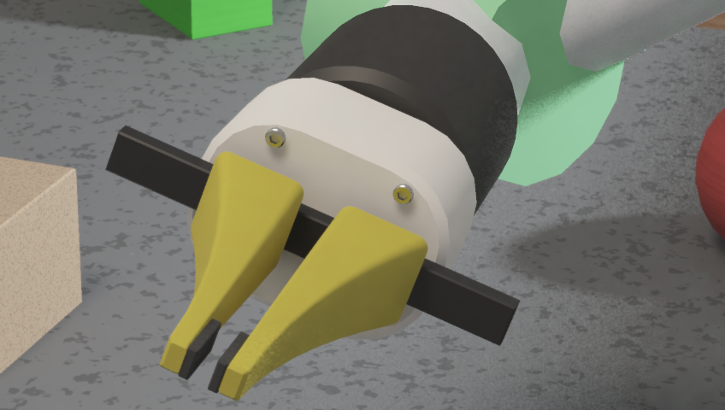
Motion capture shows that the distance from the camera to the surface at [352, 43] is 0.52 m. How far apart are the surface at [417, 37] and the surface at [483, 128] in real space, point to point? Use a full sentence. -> Measured point to point, the surface at [417, 37] and the surface at [483, 128] are 0.024 m apart.
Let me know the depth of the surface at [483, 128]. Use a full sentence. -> The depth of the surface at [483, 128] is 0.519 m.
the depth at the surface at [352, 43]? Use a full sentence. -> Relative to the camera, the surface at [352, 43] sits at a depth of 0.52 m.
